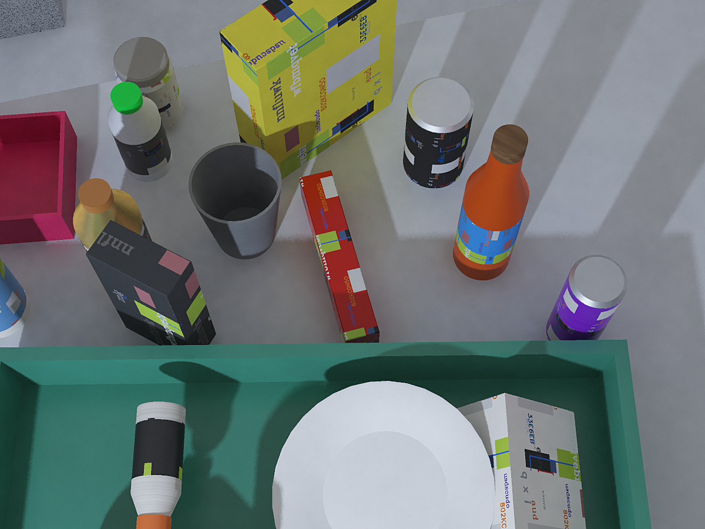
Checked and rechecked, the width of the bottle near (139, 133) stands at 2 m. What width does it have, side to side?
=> That 2 m doesn't fit this picture. I'd estimate 2 inches.
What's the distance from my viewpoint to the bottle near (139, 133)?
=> 41.5 inches.
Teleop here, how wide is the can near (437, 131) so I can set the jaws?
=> 2.5 inches.
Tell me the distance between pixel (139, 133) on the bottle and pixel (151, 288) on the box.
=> 8.9 inches.
